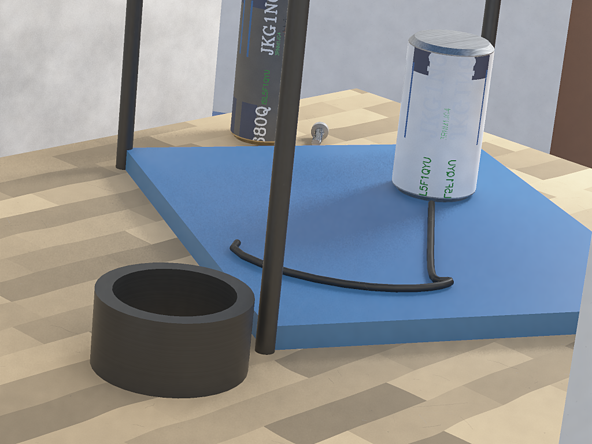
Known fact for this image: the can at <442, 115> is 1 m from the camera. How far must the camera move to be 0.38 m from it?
0.62 m.
